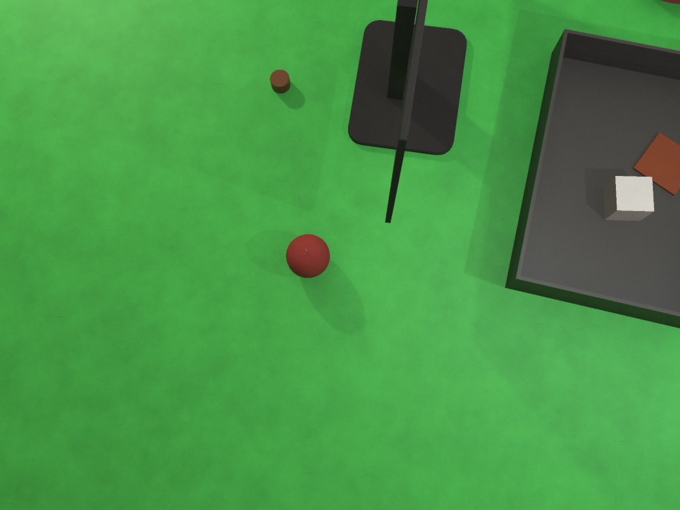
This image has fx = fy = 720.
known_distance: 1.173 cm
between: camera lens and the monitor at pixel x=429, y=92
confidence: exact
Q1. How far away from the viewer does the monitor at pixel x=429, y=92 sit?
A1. 1.173 cm can't be right. It looks like about 1.173 m.

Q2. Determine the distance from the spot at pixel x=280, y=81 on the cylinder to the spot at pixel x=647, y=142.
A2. About 0.588 m.

